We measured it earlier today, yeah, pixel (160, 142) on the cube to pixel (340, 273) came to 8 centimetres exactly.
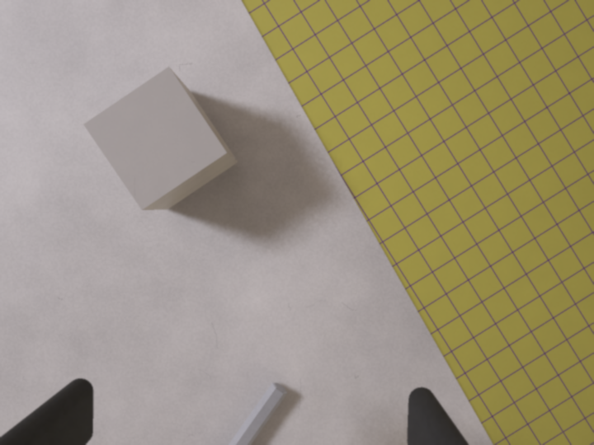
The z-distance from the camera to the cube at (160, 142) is 16 centimetres.
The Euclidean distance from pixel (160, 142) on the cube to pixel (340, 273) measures 8 centimetres.
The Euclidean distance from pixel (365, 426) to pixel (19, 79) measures 18 centimetres.
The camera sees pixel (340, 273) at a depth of 19 centimetres.
